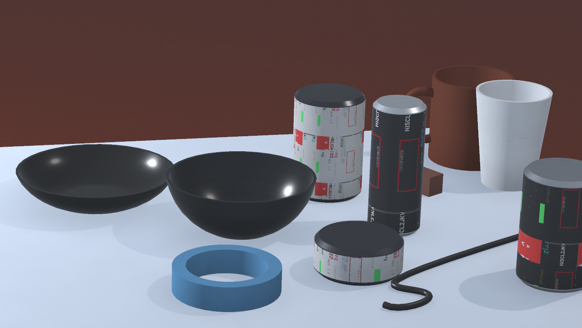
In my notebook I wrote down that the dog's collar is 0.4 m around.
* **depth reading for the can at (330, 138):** 1.9 m
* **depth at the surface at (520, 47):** 5.4 m
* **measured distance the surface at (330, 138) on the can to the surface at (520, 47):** 3.6 m
